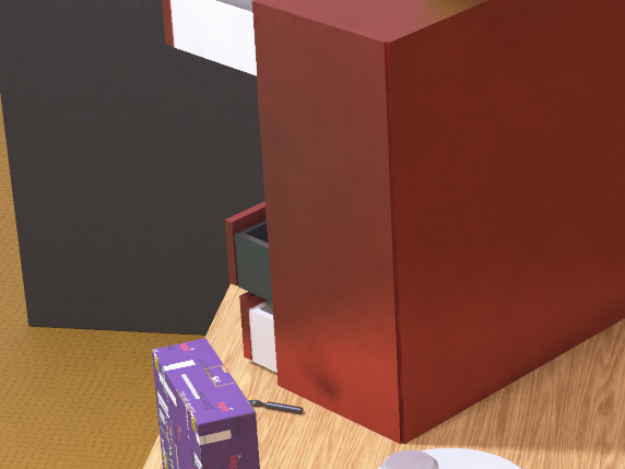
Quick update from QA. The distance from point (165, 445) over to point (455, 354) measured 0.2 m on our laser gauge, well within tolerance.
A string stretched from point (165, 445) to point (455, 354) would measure 0.2 m.
